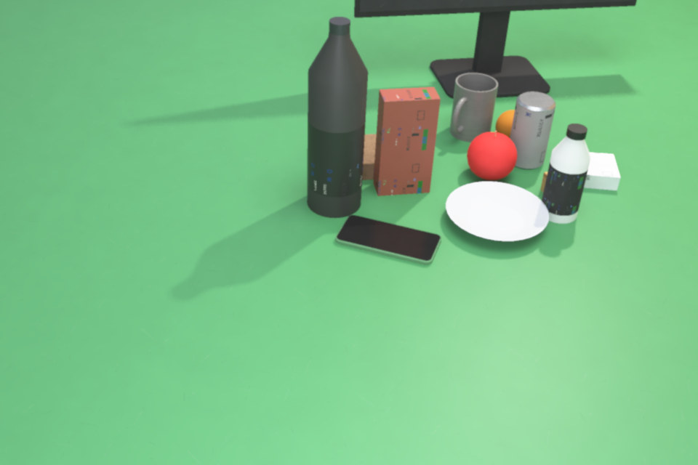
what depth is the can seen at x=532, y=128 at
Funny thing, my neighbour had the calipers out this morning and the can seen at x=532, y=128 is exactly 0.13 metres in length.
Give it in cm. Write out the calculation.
Physical size ≈ 13.0 cm, as given
Edge pixels: (522, 169), (538, 92)
Size in the image = sqrt((538 - 522)^2 + (169 - 92)^2) = 79 px
Focal length ≈ 840 px
Depth = focal length * physical size / size in the image = 840 * 13.0 / 79 = 138.2 cm
